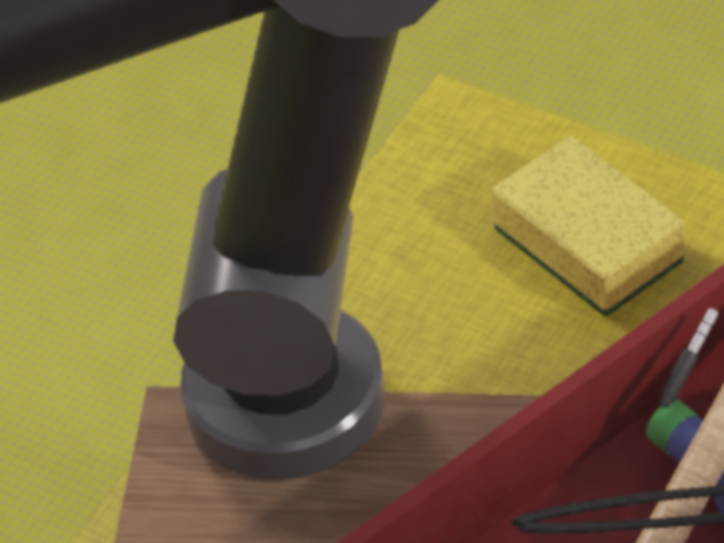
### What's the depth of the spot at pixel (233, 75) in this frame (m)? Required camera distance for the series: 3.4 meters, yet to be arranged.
3.25 meters

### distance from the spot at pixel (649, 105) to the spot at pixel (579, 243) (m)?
1.36 meters

